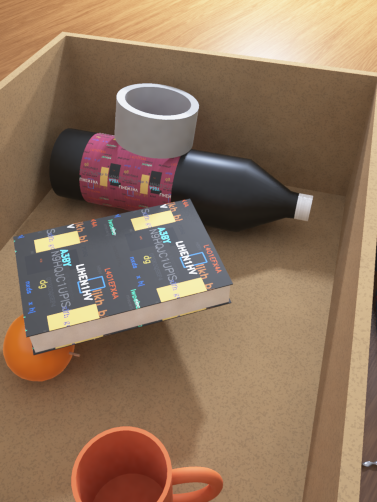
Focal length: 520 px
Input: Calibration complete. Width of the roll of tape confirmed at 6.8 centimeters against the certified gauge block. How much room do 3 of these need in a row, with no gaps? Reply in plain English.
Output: That comes to 20.4 centimeters.
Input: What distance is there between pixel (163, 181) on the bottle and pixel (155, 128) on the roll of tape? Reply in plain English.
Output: It comes to 4.6 centimeters.
